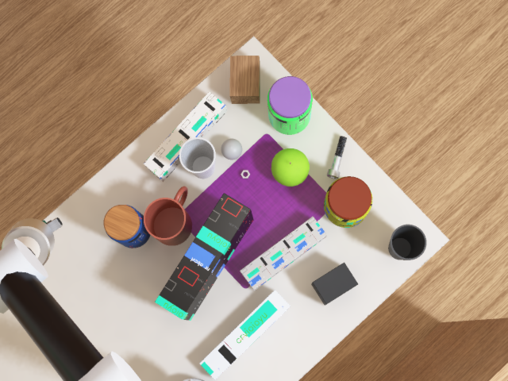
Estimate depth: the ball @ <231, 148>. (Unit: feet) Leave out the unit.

5.3

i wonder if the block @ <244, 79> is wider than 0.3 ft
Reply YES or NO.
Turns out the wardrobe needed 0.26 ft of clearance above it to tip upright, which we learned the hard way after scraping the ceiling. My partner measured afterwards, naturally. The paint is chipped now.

NO

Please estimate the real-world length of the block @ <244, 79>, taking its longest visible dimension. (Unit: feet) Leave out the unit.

0.3

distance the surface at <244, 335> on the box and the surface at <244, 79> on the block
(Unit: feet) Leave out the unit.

1.6

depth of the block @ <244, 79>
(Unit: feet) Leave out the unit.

5.3

